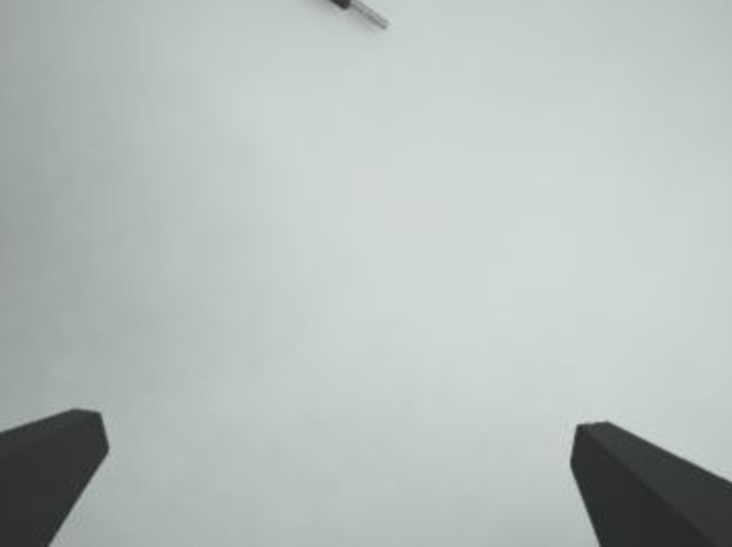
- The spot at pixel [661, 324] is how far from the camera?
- roughly 18.6 cm
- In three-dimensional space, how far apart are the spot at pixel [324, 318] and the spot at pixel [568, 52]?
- roughly 14.5 cm
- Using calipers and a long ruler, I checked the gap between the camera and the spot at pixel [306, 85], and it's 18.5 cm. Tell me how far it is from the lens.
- 18.5 cm
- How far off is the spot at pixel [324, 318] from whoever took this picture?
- roughly 20.3 cm
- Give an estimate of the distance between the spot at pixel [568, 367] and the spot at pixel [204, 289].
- roughly 16.5 cm
